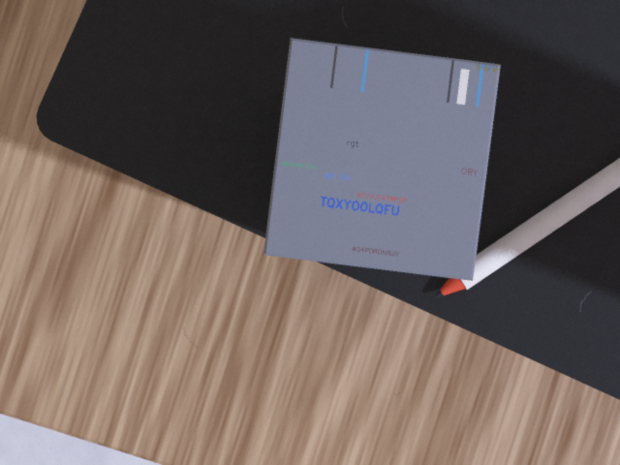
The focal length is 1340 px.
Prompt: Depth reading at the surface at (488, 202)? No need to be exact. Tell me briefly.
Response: It's about 64 cm away.

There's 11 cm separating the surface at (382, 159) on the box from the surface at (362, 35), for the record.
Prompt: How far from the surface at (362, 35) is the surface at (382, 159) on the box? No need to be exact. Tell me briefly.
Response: According to the information above, 11 cm.

